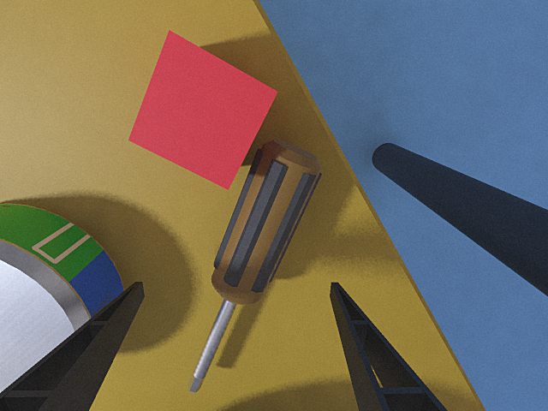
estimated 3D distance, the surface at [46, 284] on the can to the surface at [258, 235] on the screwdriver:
3 inches.
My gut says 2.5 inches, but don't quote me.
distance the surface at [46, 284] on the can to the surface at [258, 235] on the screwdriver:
3 inches.
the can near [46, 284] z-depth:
4.3 inches.
